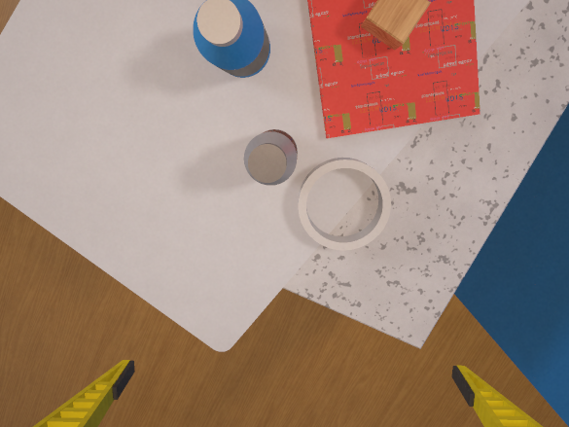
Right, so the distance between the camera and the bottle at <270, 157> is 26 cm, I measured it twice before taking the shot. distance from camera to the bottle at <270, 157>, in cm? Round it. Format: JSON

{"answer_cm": 26}

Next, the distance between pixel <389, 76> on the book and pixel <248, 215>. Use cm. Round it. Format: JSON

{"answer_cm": 15}

